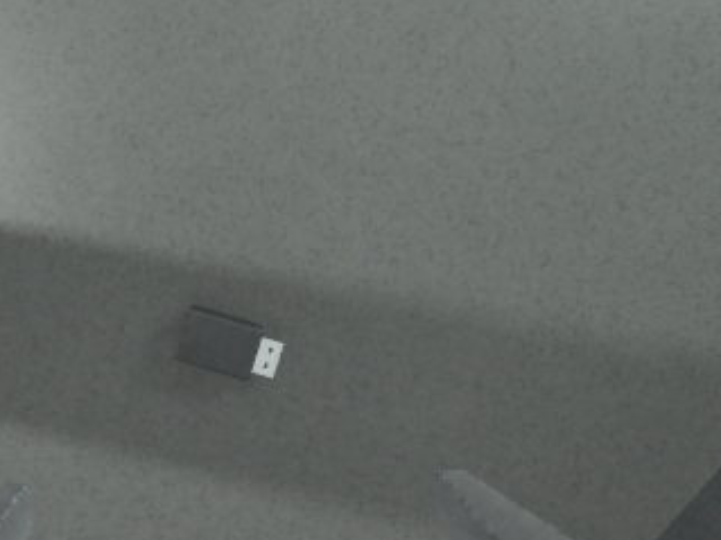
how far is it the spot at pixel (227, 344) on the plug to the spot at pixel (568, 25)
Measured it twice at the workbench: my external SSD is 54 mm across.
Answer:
176 mm
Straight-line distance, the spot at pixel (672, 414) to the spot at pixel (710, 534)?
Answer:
54 mm
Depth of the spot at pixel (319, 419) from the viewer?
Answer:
259 mm
